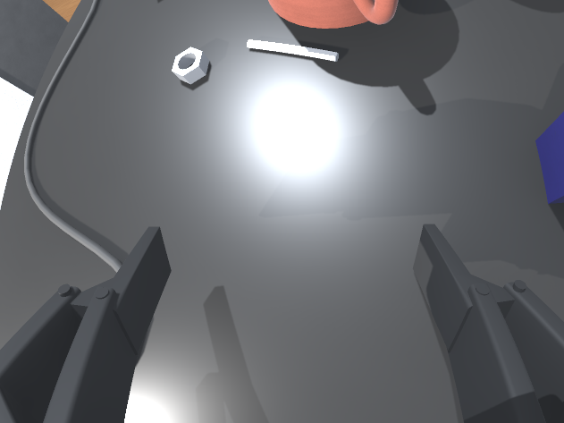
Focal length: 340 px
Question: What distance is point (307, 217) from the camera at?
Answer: roughly 0.155 m

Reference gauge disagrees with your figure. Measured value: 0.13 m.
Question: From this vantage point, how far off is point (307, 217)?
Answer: 0.13 m

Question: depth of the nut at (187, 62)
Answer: roughly 0.161 m

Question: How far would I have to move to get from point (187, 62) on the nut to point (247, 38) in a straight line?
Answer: roughly 0.034 m

